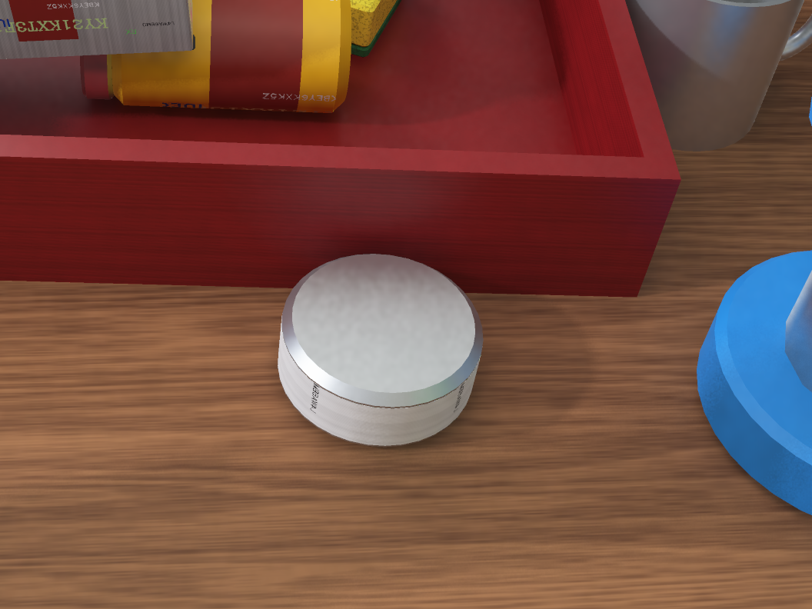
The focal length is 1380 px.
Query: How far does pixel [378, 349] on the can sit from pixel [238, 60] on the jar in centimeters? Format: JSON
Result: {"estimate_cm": 17.8}
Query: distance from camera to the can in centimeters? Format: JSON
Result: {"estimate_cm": 56.6}
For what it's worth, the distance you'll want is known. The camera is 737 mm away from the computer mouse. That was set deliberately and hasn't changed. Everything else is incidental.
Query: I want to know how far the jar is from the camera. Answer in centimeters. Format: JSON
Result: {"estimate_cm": 66.3}
